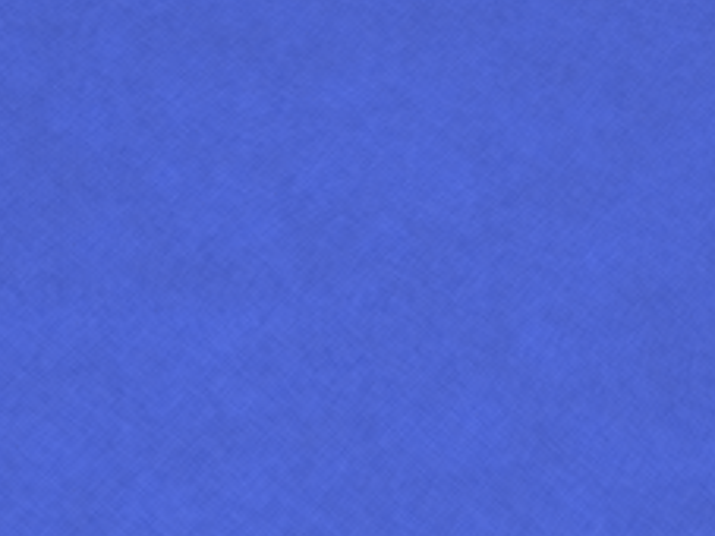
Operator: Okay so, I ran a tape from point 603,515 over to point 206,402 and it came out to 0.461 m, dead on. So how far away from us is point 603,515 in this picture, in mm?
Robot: 1316 mm.
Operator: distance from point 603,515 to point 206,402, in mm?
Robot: 461 mm.
